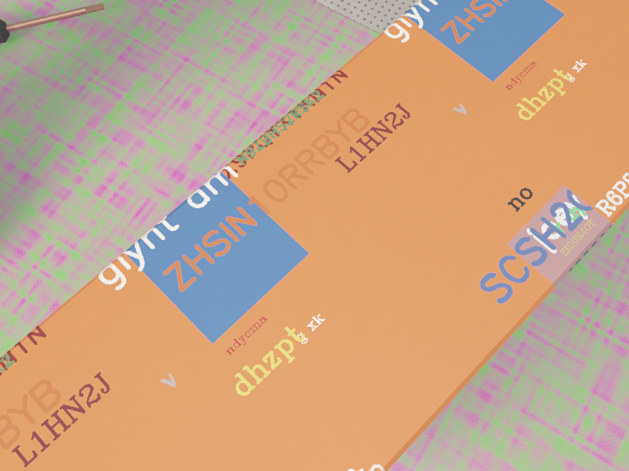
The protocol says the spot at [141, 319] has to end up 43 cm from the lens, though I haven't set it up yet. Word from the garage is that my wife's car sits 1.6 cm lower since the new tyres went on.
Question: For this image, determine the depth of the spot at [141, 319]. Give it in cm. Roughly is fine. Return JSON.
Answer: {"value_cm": 12}

